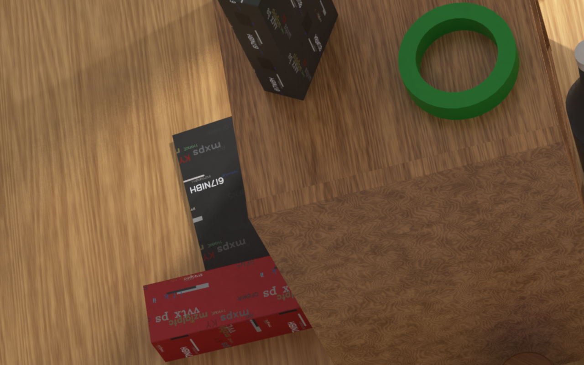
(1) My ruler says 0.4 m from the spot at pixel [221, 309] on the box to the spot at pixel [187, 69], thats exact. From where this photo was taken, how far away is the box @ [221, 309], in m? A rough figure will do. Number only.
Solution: 3.2
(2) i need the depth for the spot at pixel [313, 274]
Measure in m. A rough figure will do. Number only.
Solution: 2.8
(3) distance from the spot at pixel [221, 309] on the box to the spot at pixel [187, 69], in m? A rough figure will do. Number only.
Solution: 0.4
